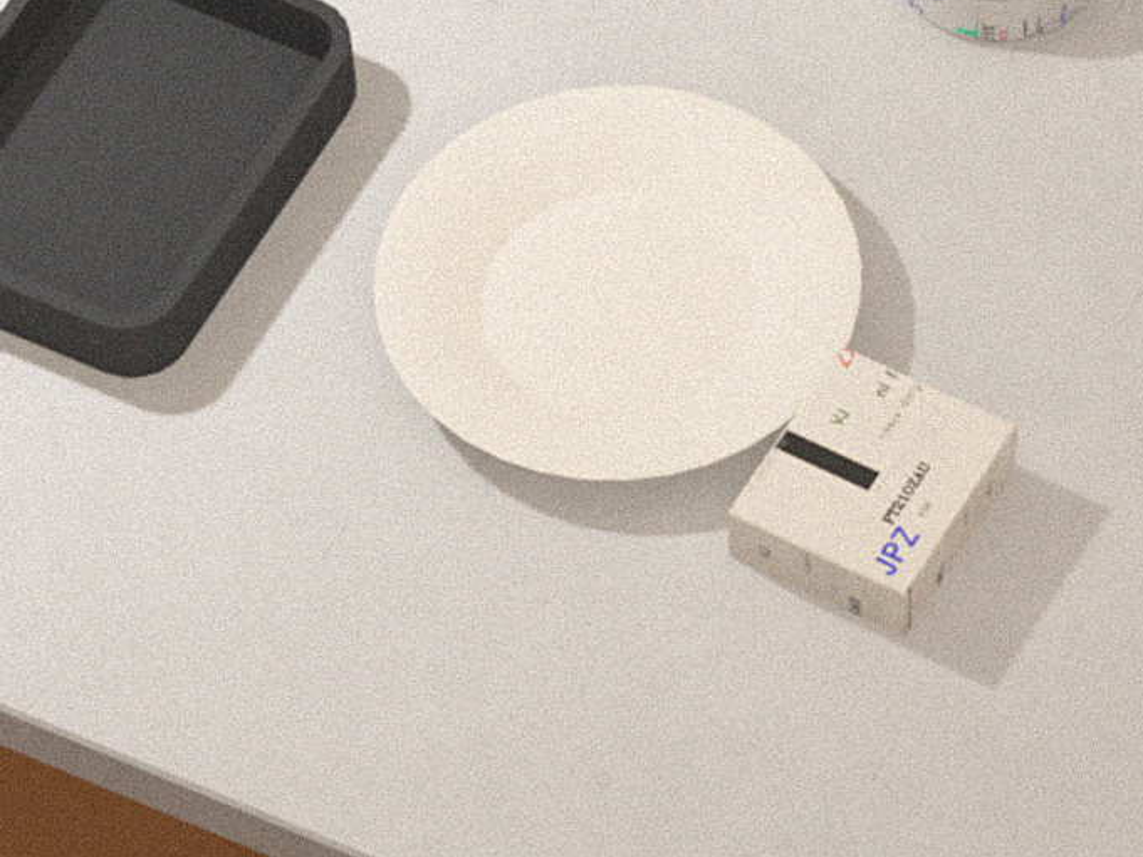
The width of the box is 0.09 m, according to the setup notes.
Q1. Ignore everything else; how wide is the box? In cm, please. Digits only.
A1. 9

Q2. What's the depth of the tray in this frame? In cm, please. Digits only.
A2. 260

